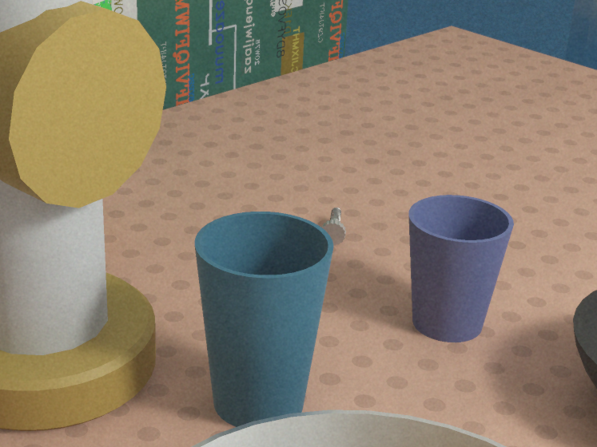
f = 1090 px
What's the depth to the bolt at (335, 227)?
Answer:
81.5 cm
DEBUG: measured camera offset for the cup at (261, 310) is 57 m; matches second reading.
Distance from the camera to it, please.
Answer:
About 57.2 cm, going by the photo. Is 57 m a typo?
